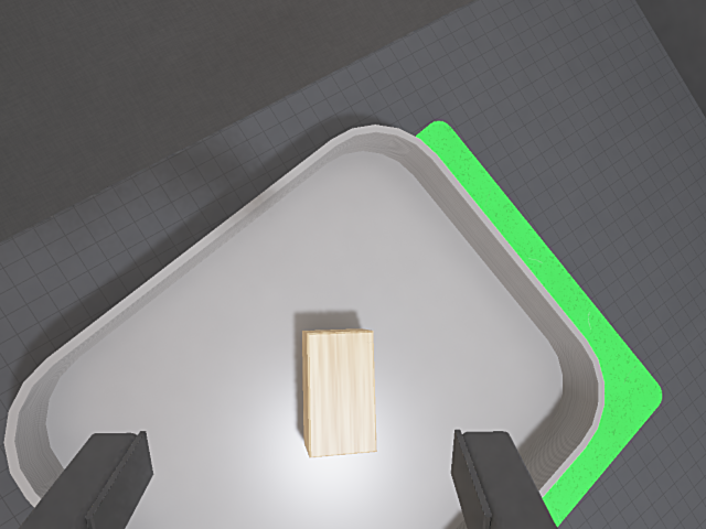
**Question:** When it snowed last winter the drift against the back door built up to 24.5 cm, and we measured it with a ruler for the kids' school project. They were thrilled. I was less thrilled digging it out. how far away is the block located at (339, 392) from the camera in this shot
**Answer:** Approximately 28 cm.

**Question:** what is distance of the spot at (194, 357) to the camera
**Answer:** Approximately 29.3 cm.

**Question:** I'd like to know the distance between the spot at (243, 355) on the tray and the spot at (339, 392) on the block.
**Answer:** Approximately 7.1 cm.

